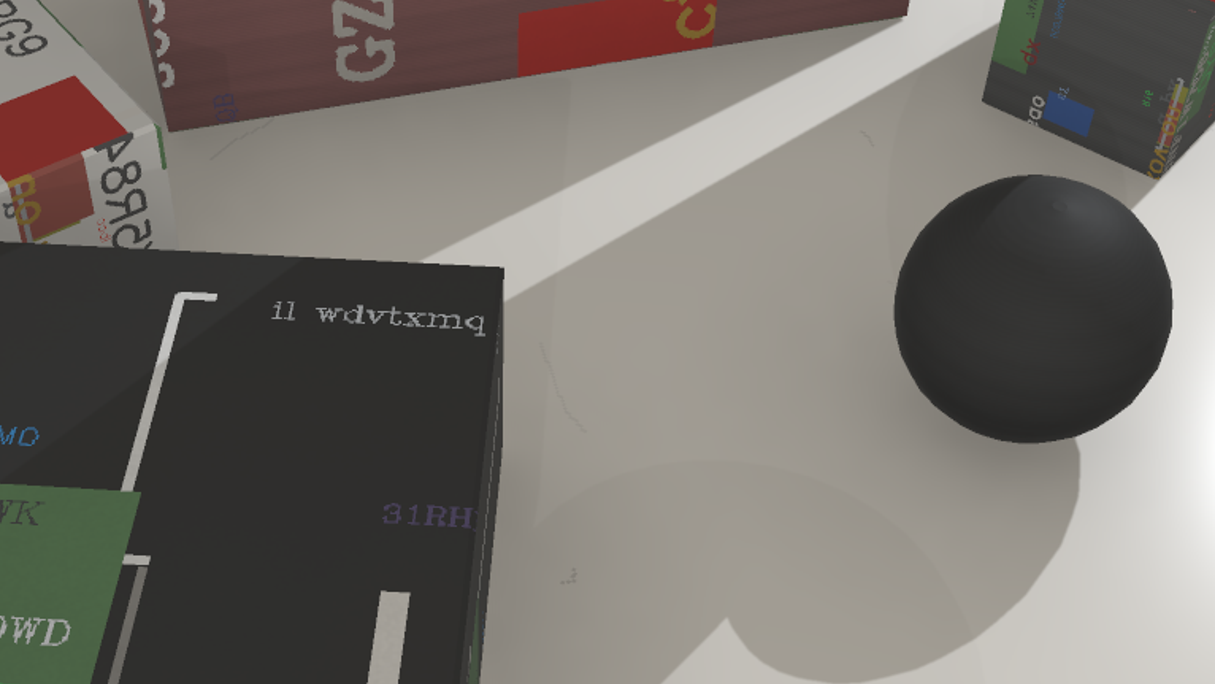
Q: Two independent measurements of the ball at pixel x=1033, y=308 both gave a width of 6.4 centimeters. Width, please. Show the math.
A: Physical size = 6.4 cm, as given
There's nothing to calculate: the width is 6.4 cm.
